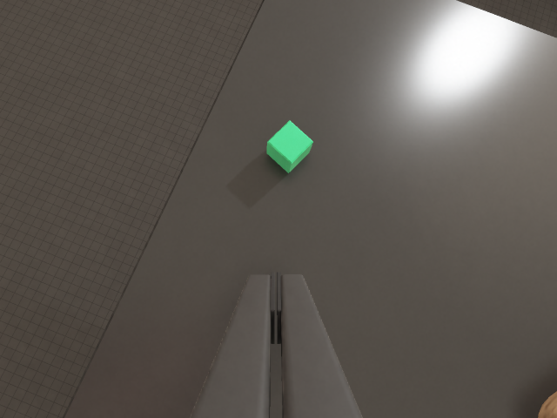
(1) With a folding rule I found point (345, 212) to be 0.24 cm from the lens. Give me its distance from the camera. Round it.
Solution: That 0.24 cm doesn't fit this picture. I'd estimate 0.24 metres.
